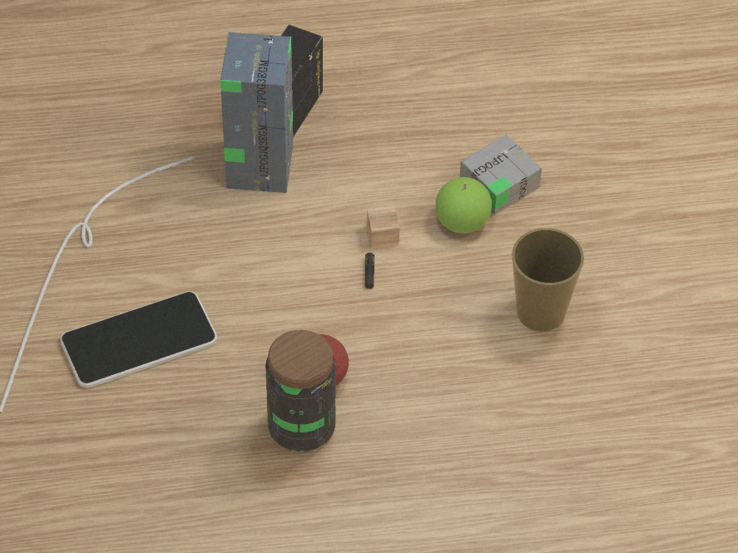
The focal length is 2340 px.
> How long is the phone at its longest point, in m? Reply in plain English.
Roughly 0.16 meters at its longest.
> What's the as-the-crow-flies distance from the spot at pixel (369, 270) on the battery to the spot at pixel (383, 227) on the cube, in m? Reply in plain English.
Estimated: 0.05 meters.
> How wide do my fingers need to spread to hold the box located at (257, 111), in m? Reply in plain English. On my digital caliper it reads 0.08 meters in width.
That's given as 0.08 meters.
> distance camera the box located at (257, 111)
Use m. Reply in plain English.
It's 2.68 meters away.
